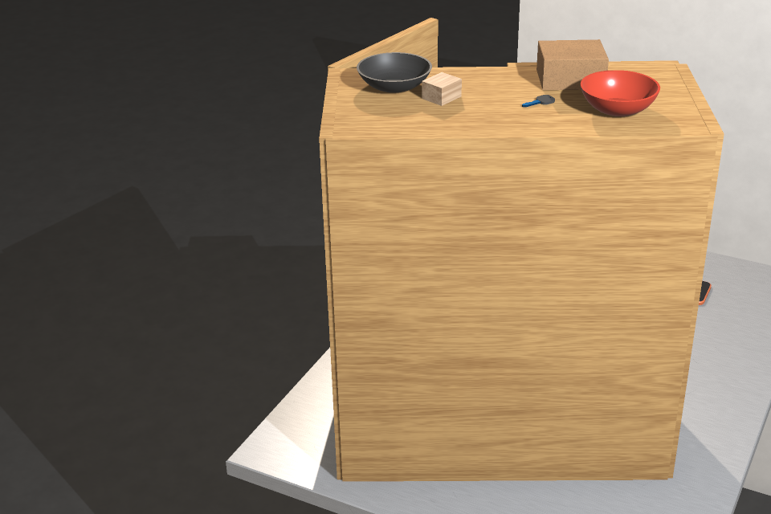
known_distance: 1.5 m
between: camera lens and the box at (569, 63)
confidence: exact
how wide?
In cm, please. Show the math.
Distance = 150.0 cm (from the question)
Endpoints: (536, 65), (607, 64)
Size in the image = sqrt((607 - 536)^2 + (65 - 64)^2) = 71 px
Focal length: about 1170 px
Actual size = distance * size in the image / focal length = 150.0 * 71 / 1170 = 9.1 cm
